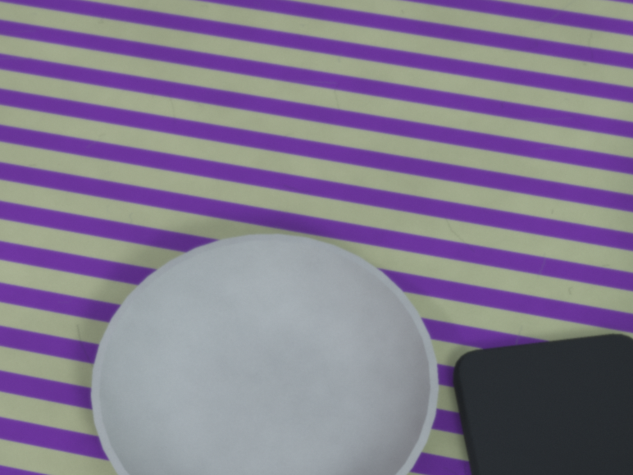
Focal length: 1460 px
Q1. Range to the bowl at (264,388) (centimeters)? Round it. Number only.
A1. 55

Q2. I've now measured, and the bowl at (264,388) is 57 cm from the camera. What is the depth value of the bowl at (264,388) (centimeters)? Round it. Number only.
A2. 57

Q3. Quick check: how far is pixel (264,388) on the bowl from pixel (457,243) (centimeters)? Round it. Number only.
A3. 11

